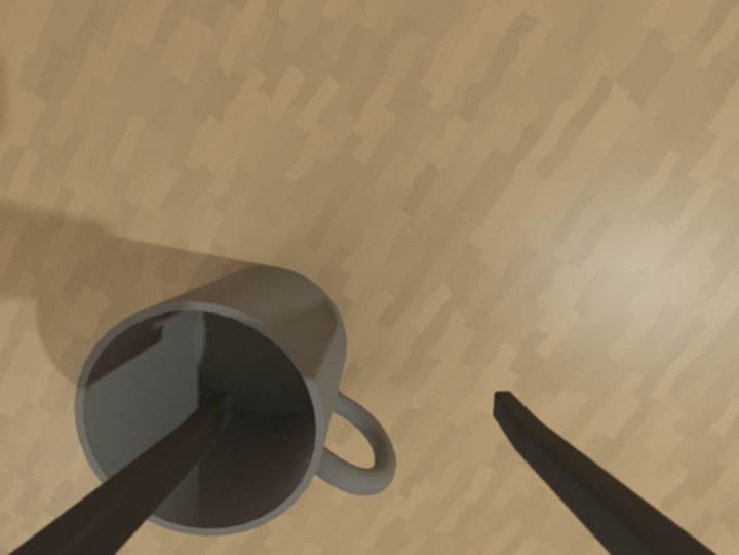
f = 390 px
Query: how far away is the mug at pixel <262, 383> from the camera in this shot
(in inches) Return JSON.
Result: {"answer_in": 8.5}
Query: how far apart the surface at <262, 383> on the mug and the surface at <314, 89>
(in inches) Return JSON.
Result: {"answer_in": 6.2}
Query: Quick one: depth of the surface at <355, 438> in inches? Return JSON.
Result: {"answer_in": 8.8}
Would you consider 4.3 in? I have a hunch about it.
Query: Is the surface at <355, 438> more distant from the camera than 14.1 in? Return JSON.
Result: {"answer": false}
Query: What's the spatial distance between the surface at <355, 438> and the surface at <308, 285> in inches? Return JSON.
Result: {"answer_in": 3.8}
